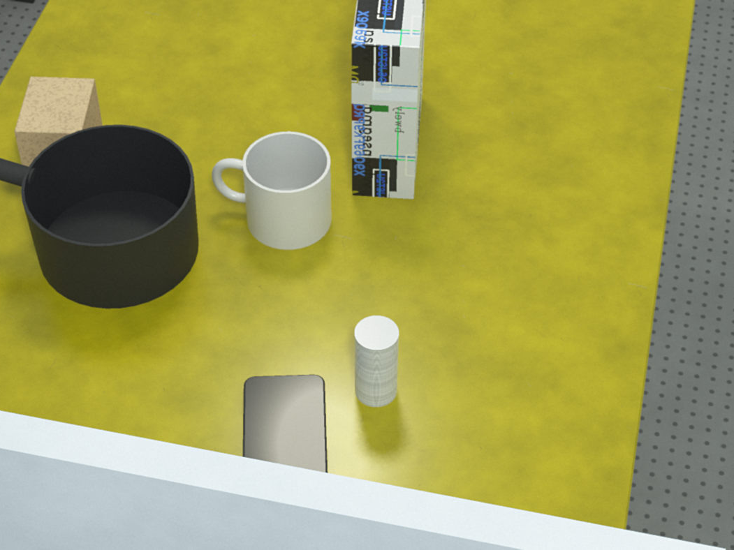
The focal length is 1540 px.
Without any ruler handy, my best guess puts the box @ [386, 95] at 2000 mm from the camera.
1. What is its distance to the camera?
approx. 1534 mm
